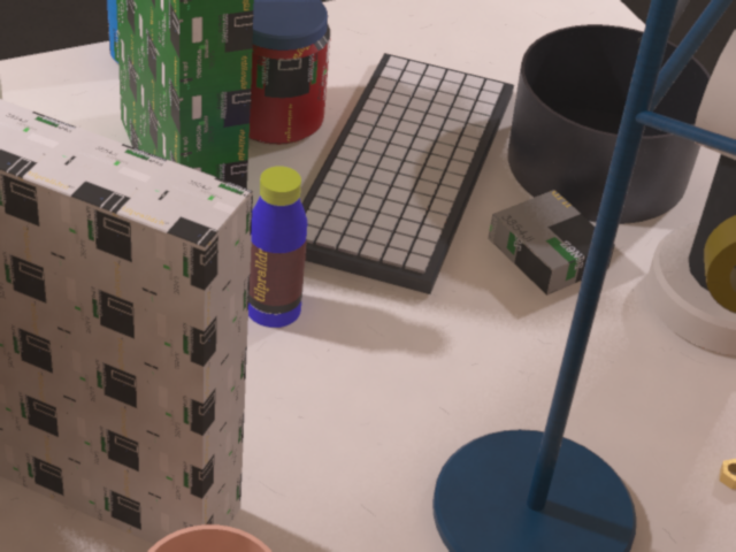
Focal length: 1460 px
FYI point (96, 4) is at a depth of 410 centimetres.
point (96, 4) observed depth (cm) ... 410
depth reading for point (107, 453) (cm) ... 121.5
